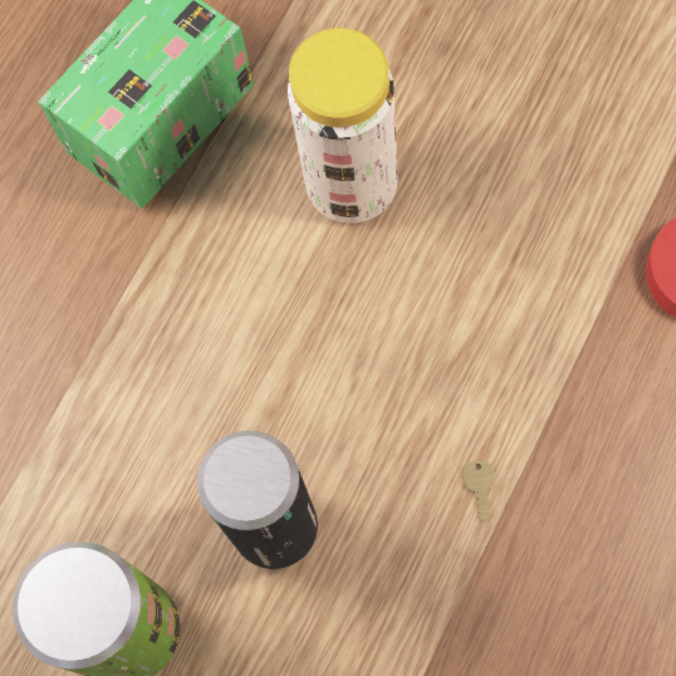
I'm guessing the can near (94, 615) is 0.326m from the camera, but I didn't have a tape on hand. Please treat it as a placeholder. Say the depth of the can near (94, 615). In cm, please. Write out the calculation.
Real size ~ 6.3 cm
Edge pixels: (77, 672), (117, 554)
Size in the image = sqrt((117 - 77)**2 + (672 - 554)**2) = 125 px
Focal length ~ 1290 px
Distance from the camera = focal length * real size / size in the image = 1290 * 6.3 / 125 = 65.0 cm
